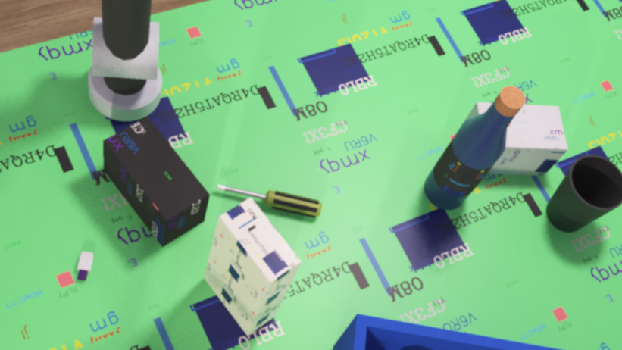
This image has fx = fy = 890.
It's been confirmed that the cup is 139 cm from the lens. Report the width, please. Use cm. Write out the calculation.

Distance from the camera ≈ 139.0 cm (given)
Opposite edges: (546, 212), (620, 169)
Span in the image = √((620 − 546)² + (212 − 169)²) = 86 px
Real span = distance from the camera × span in the image ÷ focal length = 139.0 × 86 ÷ 890 = 13.4 cm
